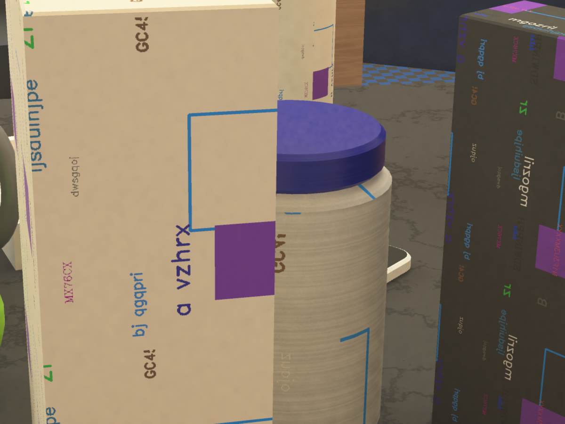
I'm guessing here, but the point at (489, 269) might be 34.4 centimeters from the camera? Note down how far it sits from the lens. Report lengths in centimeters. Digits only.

47.5

